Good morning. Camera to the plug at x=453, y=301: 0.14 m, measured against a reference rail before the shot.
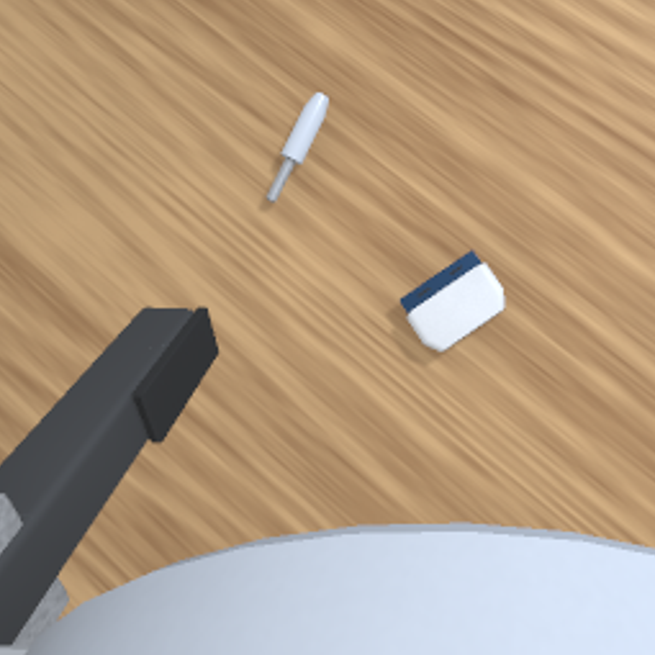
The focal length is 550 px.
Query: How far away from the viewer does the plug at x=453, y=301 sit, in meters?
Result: 0.14
